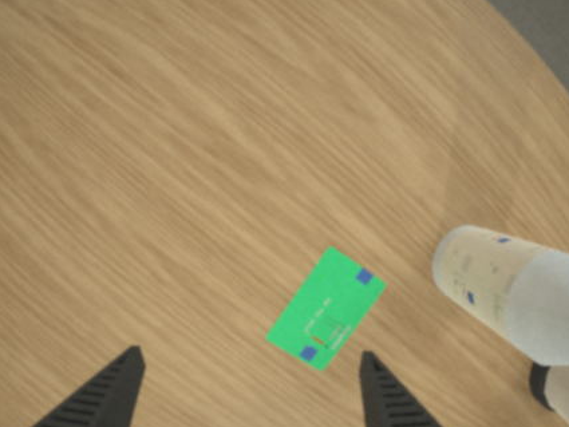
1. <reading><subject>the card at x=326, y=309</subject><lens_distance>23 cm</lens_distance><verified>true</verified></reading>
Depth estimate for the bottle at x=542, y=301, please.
12.6 cm
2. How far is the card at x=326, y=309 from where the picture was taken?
23 cm
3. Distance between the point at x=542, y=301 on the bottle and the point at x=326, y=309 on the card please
13 cm
